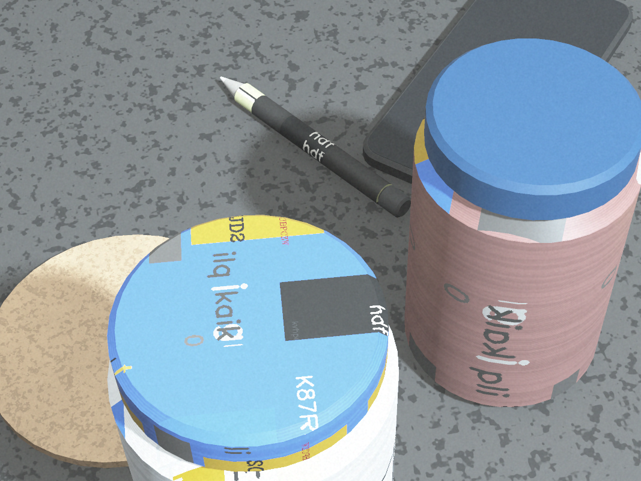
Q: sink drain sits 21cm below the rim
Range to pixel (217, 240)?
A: 29cm
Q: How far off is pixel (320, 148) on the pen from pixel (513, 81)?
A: 14.6cm
